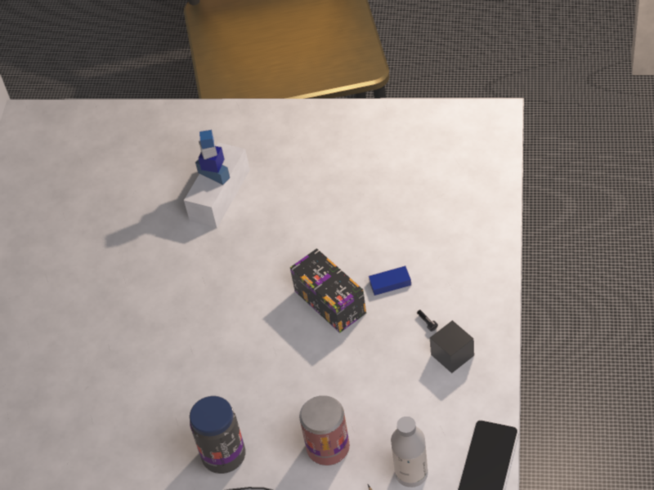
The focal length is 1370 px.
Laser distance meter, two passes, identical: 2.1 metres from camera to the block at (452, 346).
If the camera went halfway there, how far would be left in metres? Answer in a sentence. It works out to 1.05 metres.
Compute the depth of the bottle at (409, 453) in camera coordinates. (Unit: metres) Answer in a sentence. The camera is 1.94 metres from the bottle at (409, 453).
